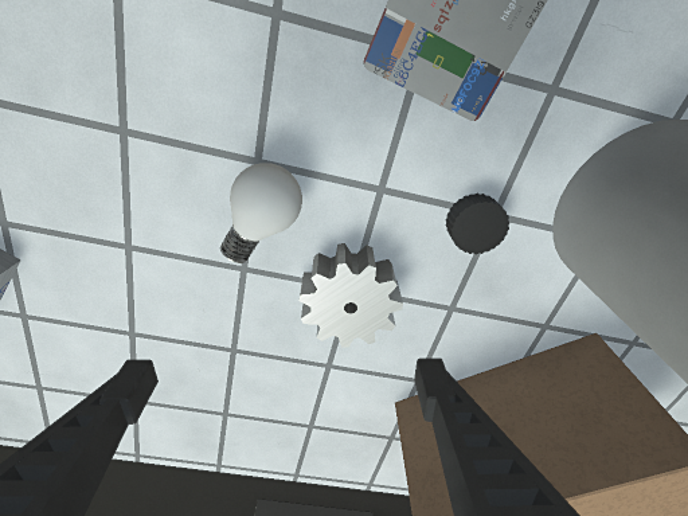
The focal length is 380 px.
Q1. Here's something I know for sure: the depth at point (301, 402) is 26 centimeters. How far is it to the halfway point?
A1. 13 centimeters

